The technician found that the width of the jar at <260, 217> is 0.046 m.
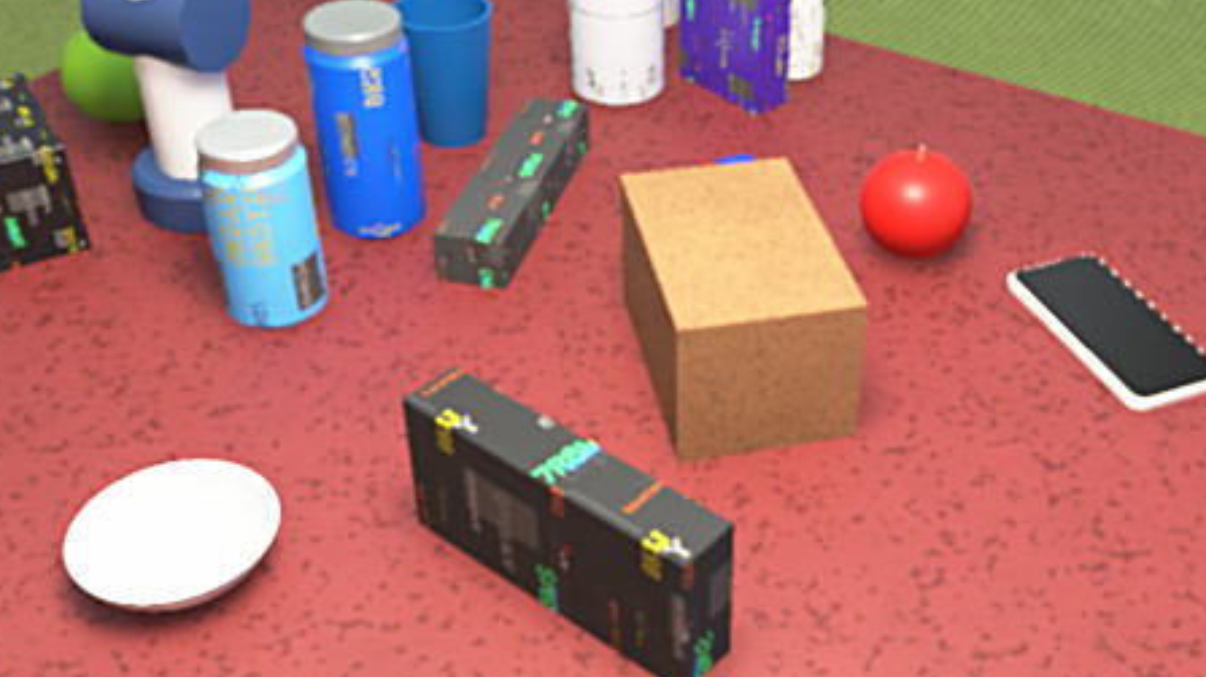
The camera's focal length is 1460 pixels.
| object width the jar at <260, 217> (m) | 0.046 |
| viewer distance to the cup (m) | 0.805 |
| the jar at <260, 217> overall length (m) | 0.101 |
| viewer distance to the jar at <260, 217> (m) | 0.656 |
